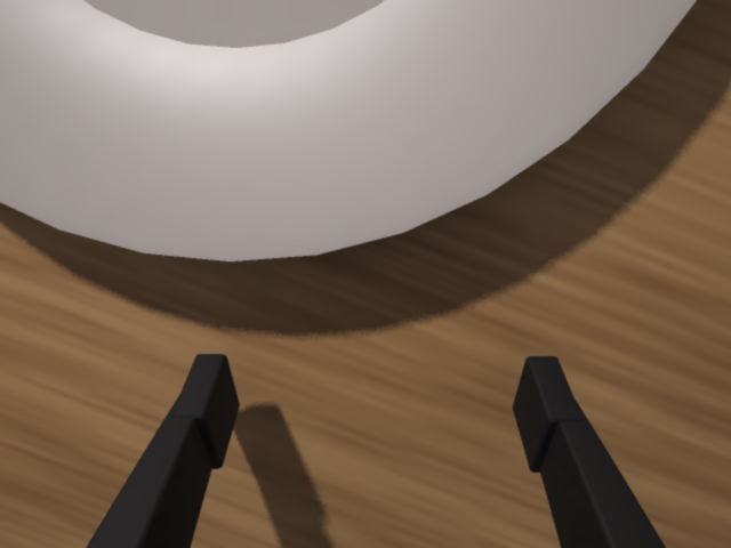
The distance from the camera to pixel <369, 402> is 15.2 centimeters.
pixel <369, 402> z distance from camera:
15.2 centimeters
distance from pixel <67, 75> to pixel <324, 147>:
7.3 centimeters
